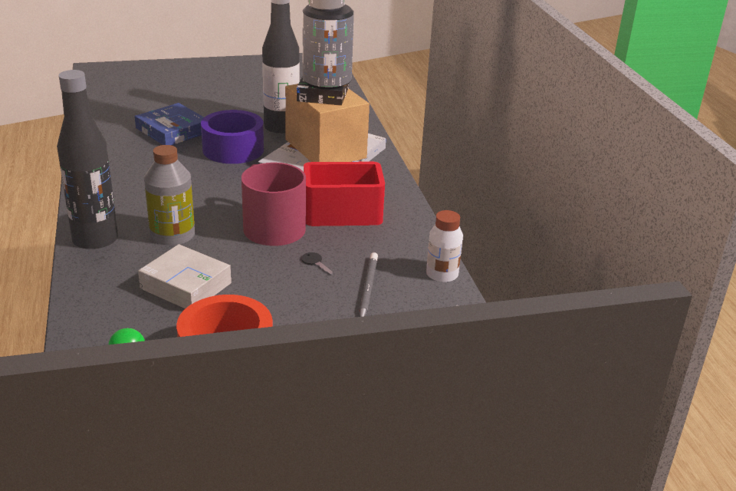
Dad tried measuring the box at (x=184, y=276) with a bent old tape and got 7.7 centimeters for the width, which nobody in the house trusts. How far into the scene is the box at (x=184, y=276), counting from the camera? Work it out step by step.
Actual size ≈ 9.3 cm
Endpoints: (149, 263), (218, 291)
Size in the image = sqrt((218 - 149)^2 + (291 - 263)^2) = 74 px
Focal length ≈ 890 px
Distance = focal length * actual size / size in the image = 890 * 9.3 / 74 = 111.9 cm
